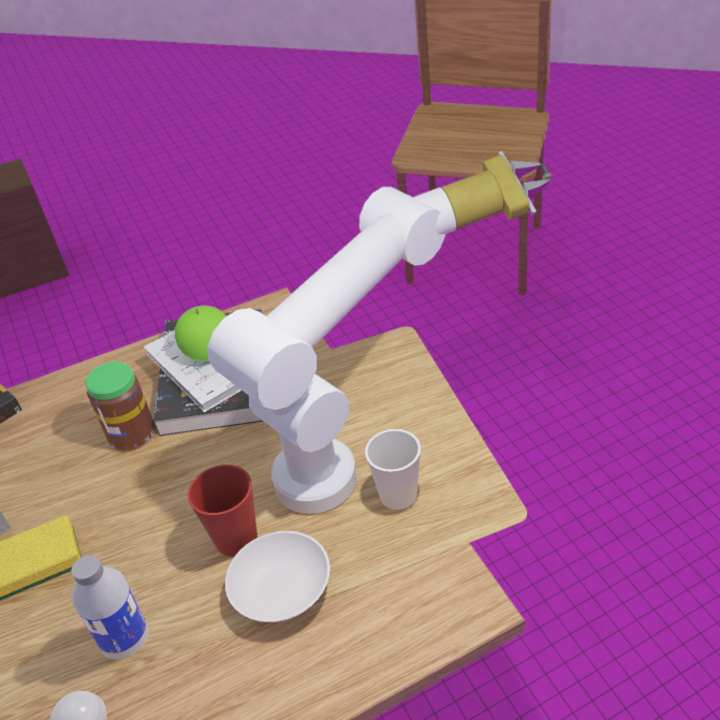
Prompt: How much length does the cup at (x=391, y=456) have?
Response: 105 millimeters.

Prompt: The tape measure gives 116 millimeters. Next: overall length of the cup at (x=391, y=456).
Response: 116 millimeters.

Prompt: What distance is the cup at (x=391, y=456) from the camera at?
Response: 1315 millimeters.

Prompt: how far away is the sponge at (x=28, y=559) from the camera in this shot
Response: 1230 millimeters.

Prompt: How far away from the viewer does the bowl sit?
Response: 1224 millimeters.

